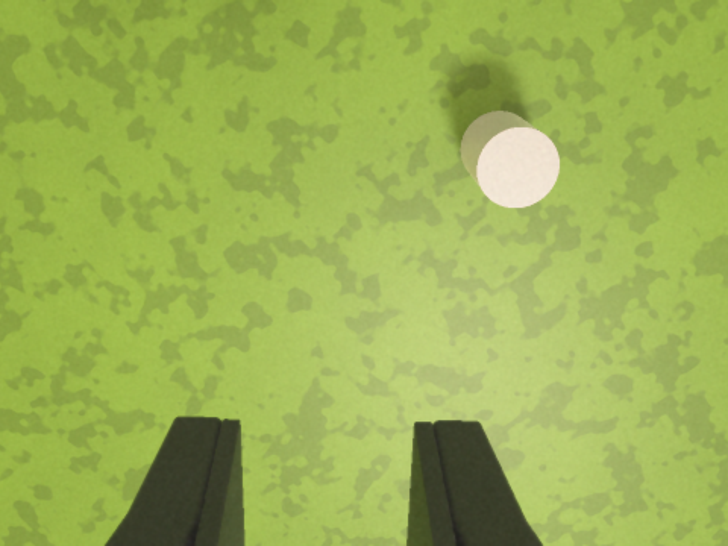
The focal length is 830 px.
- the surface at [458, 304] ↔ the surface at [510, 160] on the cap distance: 5.2 cm.
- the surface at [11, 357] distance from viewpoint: 23.3 cm.
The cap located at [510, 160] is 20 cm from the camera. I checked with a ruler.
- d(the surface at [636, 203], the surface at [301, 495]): 13.2 cm.
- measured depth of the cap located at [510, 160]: 20 cm.
